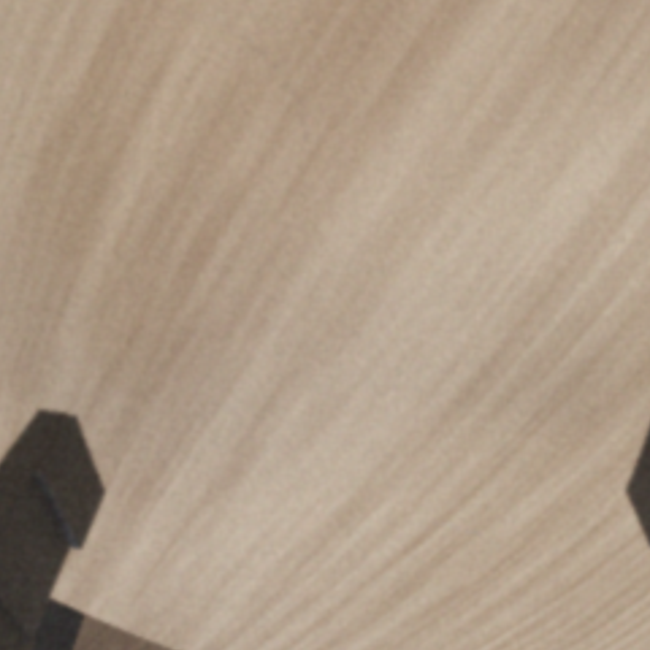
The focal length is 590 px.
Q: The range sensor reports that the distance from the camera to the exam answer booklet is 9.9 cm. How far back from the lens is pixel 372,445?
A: around 12.9 cm
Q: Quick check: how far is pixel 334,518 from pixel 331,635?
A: around 6.4 cm
